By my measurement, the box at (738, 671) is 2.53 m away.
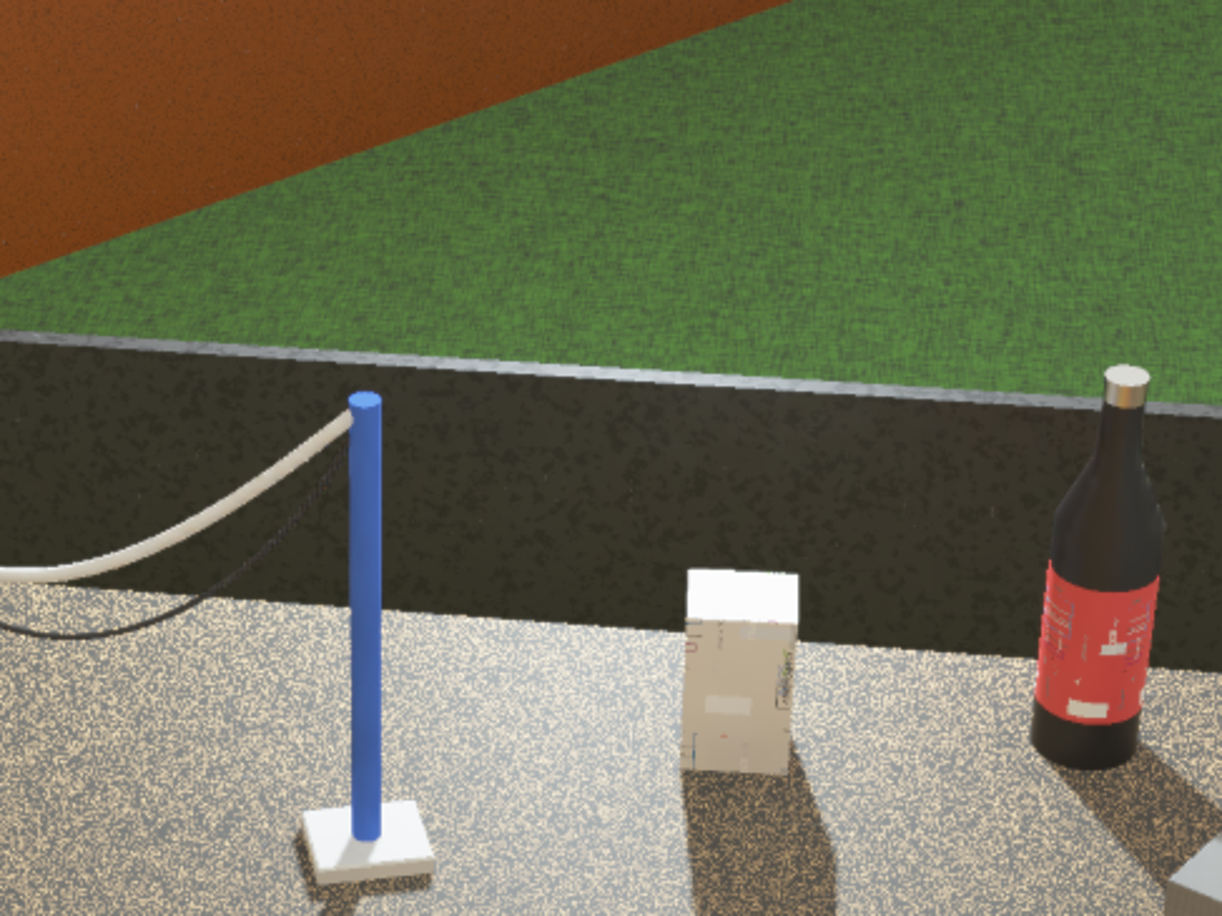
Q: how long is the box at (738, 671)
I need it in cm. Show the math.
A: Distance ≈ 253.0 cm (your figure)
Endpoints: (734, 772), (744, 574)
Span in the image = sqrt((744 - 734)^2 + (772 - 574)^2) = 198 px
Focal length ≈ 3530 px
Real span = distance * span in the image / focal length = 253.0 * 198 / 3530 = 14.2 cm
